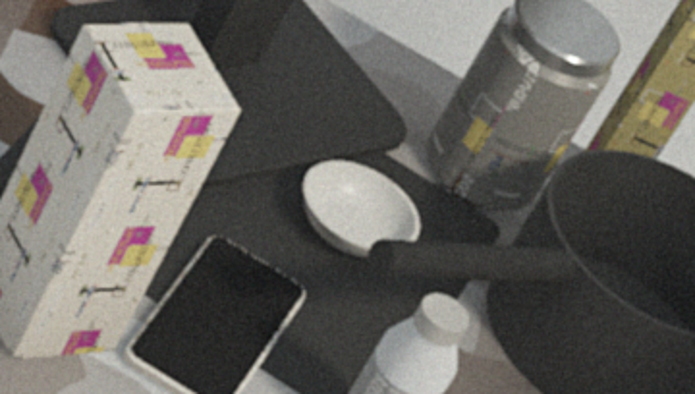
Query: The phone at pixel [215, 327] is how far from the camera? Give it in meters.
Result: approximately 1.77 m
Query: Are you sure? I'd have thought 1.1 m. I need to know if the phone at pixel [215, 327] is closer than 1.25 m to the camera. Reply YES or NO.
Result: NO
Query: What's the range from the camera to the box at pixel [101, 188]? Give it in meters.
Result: approximately 1.61 m
